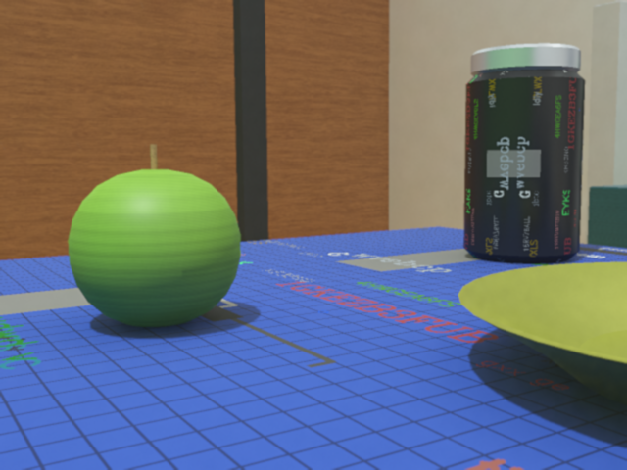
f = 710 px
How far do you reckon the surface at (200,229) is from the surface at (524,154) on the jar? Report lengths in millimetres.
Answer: 242 mm
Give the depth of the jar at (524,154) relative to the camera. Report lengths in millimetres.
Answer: 431 mm
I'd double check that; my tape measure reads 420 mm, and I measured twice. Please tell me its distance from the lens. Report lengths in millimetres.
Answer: 420 mm
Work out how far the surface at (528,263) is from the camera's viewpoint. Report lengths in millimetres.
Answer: 432 mm
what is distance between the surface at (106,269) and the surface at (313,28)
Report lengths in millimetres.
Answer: 4022 mm
